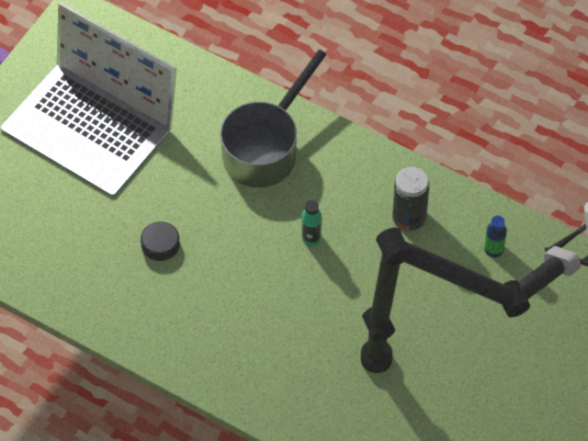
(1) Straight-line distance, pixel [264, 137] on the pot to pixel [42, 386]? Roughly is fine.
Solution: 3 ft
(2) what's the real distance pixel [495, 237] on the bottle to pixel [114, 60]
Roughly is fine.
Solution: 3 ft
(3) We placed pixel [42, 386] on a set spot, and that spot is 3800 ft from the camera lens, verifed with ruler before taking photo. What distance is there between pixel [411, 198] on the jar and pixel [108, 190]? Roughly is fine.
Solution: 2 ft
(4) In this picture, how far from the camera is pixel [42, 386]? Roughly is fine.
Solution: That 3800 ft doesn't fit this picture. I'd estimate 19 ft.
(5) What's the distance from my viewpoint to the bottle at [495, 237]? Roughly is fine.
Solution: 16 ft
